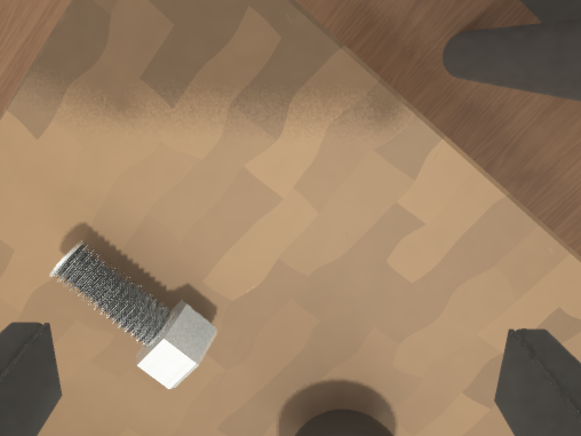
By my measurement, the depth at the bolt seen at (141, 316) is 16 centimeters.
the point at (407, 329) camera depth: 18 centimeters
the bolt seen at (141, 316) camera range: 16 centimeters
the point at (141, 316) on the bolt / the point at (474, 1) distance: 73 centimeters
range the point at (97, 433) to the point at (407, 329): 14 centimeters
